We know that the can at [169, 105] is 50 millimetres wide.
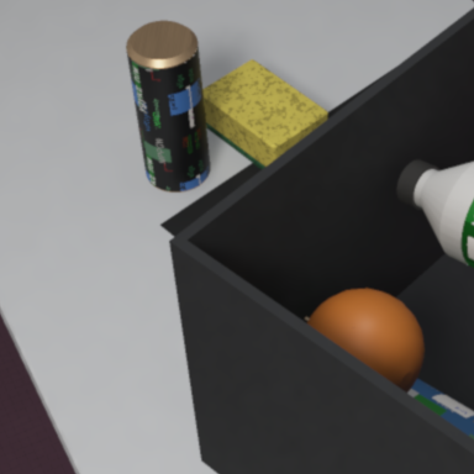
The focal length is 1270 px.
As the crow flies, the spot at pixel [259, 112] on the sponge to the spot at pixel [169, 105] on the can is 100 millimetres.
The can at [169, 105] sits 944 millimetres from the camera.
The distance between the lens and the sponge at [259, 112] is 1021 millimetres.
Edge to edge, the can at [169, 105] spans 50 millimetres.
